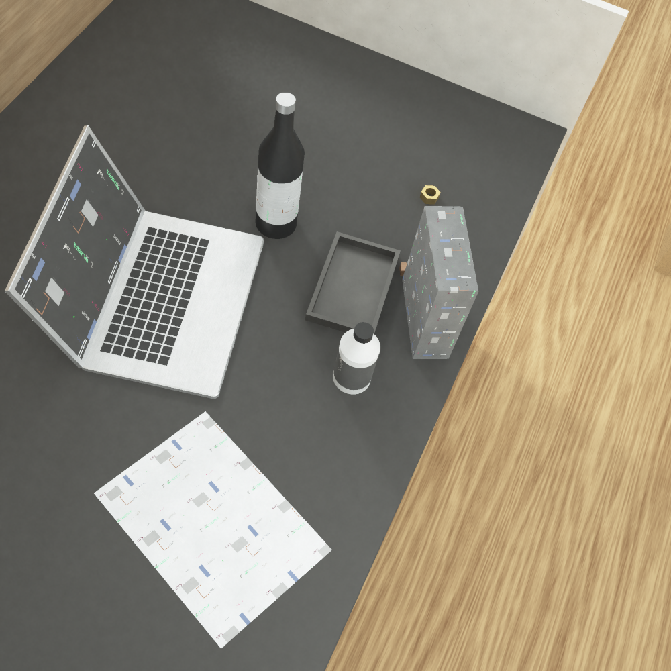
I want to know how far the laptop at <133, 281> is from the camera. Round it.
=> 1.5 meters.
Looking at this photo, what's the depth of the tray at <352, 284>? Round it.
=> 1.5 meters.
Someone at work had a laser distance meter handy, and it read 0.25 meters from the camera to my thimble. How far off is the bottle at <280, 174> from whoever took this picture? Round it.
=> 1.4 meters.
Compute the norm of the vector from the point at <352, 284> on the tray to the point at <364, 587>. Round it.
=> 0.9 meters.
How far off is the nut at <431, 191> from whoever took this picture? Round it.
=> 1.7 meters.
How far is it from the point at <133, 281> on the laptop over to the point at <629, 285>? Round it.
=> 1.8 meters.
